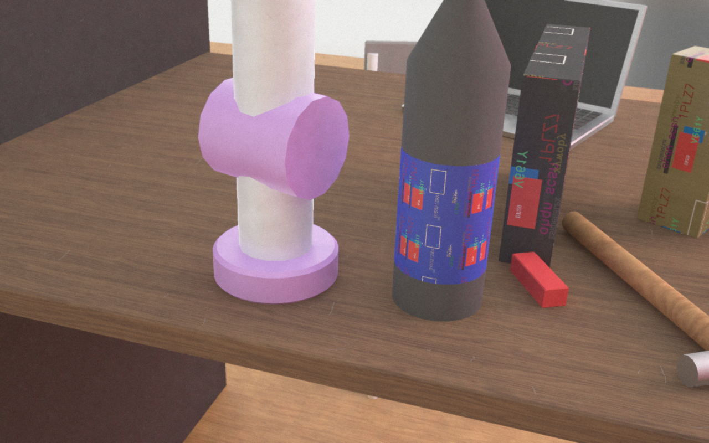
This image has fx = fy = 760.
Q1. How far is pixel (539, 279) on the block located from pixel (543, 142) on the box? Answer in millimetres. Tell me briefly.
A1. The distance is about 136 millimetres.

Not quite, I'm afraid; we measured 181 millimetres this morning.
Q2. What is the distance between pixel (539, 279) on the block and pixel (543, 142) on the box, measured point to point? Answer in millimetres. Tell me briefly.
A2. The stated value is 181 millimetres.

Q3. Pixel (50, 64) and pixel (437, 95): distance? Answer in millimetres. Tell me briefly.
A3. I get 1028 millimetres.

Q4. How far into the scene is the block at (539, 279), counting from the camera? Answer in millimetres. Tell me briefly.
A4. Depth: 987 millimetres.

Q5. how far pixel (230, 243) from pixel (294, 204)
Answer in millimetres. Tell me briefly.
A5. It comes to 121 millimetres.

